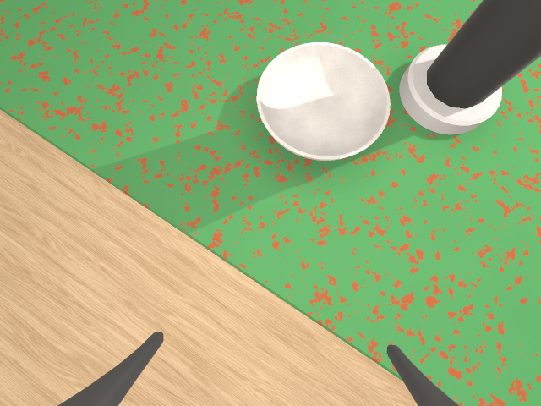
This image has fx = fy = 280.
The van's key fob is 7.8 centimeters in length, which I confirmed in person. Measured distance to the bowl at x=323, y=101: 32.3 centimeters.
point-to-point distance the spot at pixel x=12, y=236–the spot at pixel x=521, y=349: 138.2 centimeters
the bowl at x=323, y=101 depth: 32.3 centimeters
